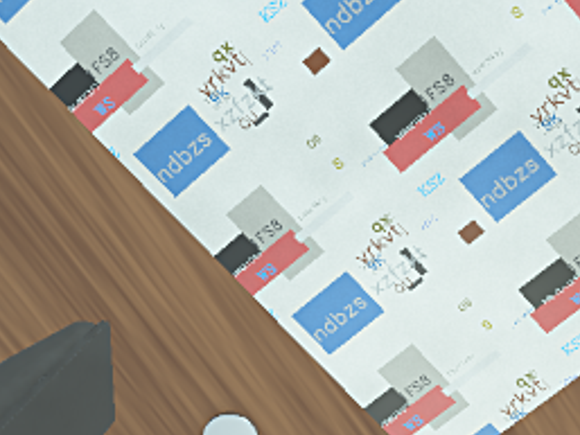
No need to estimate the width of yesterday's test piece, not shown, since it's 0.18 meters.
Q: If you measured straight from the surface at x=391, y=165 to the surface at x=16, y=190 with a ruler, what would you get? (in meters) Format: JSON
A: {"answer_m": 0.128}
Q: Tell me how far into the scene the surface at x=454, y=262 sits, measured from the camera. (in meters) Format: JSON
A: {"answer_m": 0.219}
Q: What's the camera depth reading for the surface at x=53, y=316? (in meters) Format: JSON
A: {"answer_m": 0.264}
